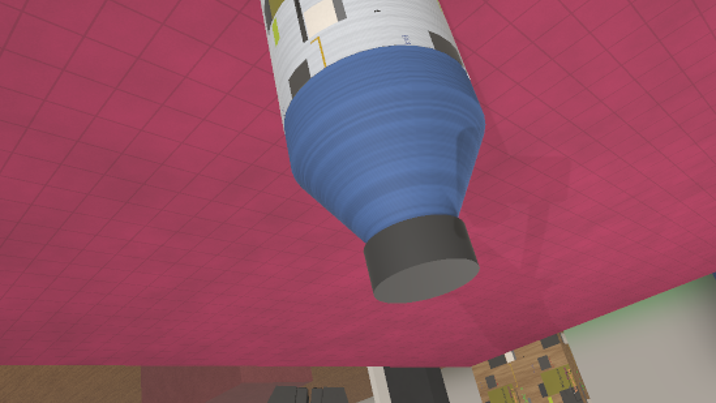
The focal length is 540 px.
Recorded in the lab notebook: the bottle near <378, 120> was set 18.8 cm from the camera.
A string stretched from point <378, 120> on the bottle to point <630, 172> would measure 50.6 cm.
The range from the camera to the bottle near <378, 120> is 18.8 cm.
